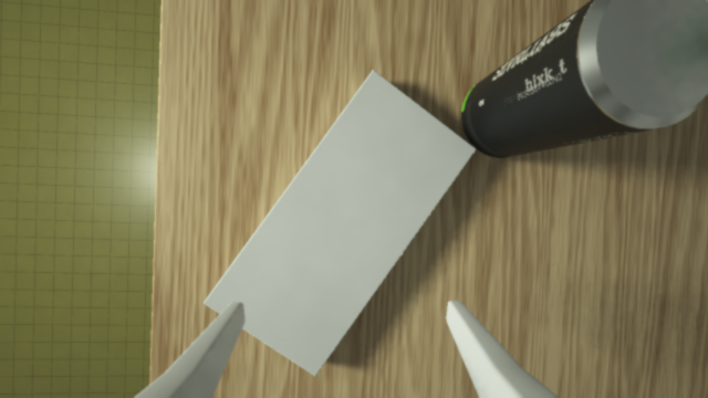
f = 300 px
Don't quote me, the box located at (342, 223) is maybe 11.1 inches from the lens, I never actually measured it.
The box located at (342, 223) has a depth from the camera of 8.6 inches.
